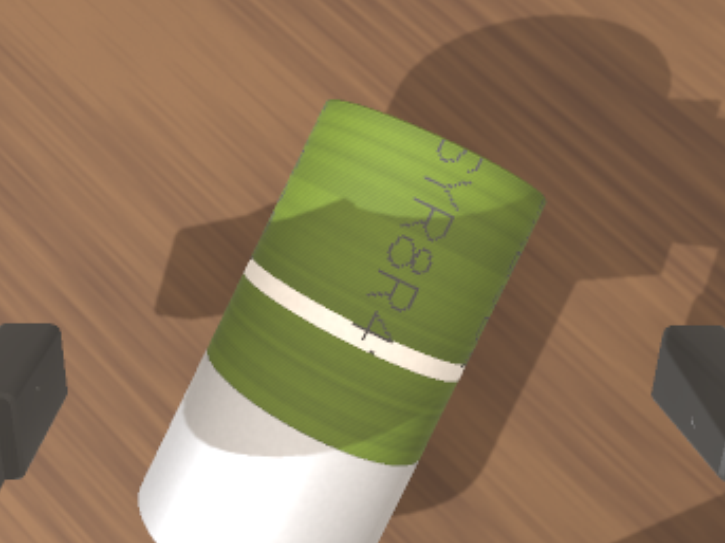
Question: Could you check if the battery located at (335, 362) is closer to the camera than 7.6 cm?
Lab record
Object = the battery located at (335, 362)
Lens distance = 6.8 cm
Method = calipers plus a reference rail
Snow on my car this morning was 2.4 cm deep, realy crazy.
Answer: Yes.

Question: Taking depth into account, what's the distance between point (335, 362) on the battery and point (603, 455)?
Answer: 4.3 cm.

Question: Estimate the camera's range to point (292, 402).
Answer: 6.8 cm.

